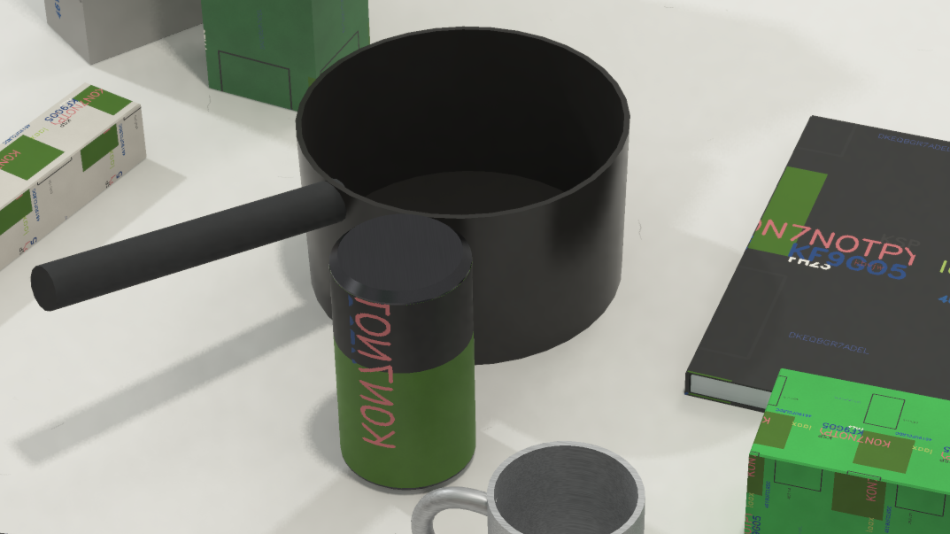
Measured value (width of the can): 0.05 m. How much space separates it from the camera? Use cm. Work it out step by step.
Actual span = 5.0 cm (your figure)
Opposite edges: (334, 353), (473, 350)
Span in the image = √((473 − 334)² + (353 − 350)²) = 139 px
Focal length ≈ 2720 px
Distance from the camera = focal length × actual span / span in the image = 2720 × 5.0 / 139 = 97.8 cm
